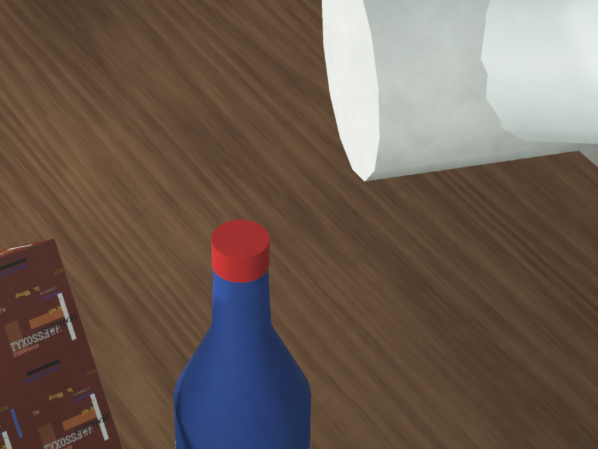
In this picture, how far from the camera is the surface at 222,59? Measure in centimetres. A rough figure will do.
about 167 cm
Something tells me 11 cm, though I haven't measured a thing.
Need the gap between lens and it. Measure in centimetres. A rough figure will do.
about 167 cm
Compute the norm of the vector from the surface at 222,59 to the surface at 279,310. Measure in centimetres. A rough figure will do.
about 30 cm
